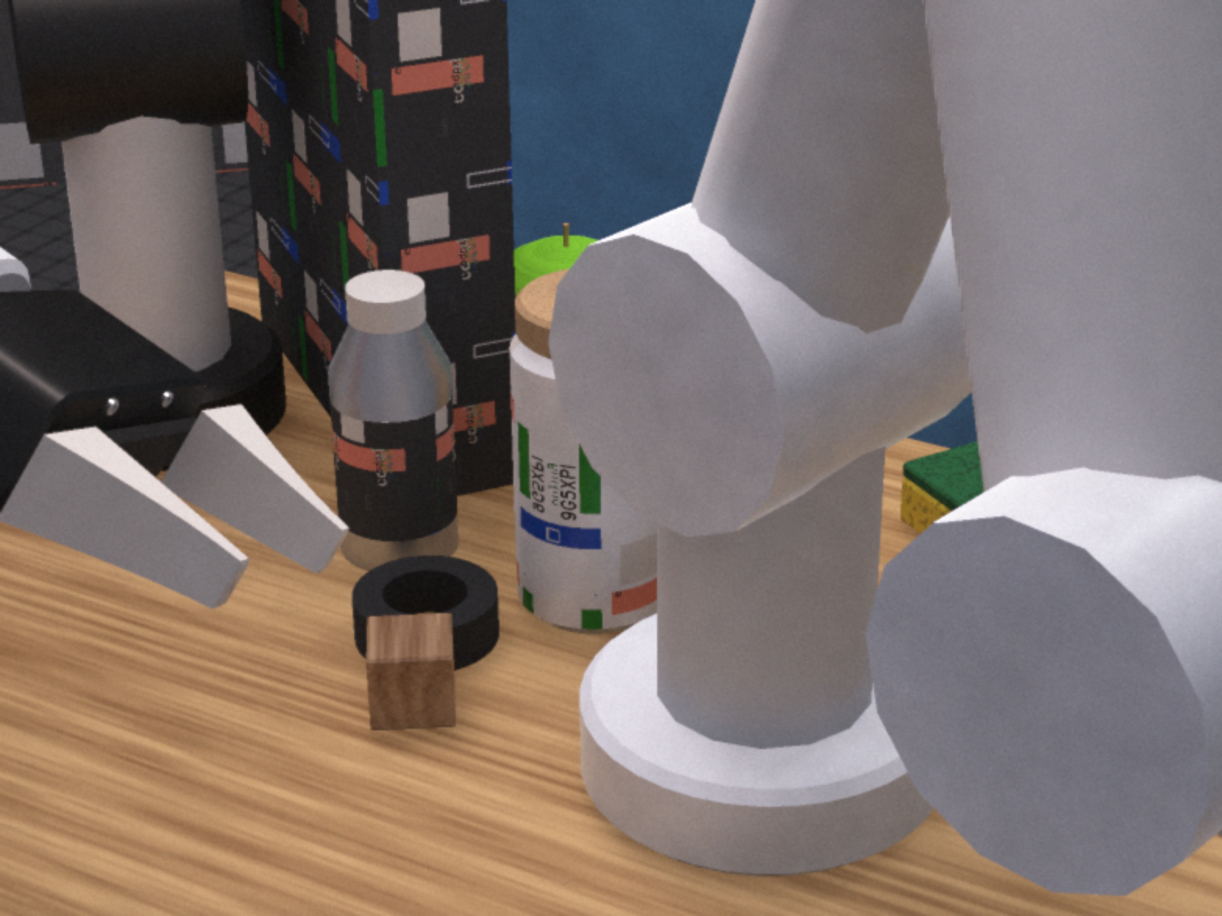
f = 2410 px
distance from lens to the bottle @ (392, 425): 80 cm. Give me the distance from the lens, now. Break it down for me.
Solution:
Distance = 80.0 cm (your figure)
So the depth is 80.0 cm.
